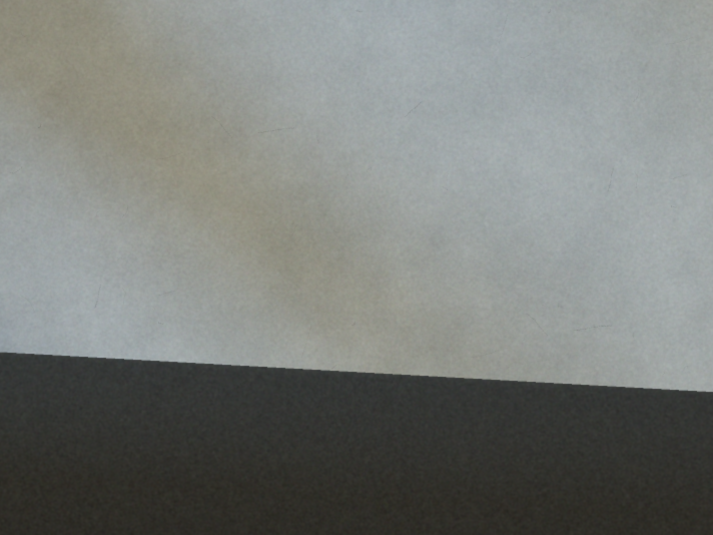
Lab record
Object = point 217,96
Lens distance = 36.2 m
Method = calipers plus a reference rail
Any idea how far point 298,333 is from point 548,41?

6.8 inches

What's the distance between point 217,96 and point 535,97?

5.6 inches

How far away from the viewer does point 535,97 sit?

36.4 inches

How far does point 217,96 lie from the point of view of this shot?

36.2 m can't be right. It looks like about 36.2 inches.

